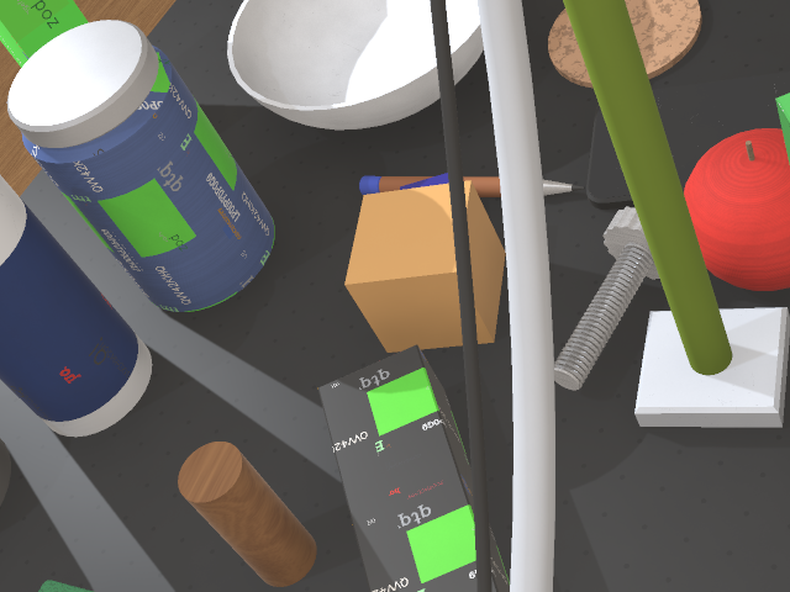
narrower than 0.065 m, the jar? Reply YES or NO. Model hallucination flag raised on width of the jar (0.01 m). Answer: NO
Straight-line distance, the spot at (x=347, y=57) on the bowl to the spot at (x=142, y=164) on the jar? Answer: Approx. 0.207 m
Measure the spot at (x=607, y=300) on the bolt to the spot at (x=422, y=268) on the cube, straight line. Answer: Approx. 0.086 m
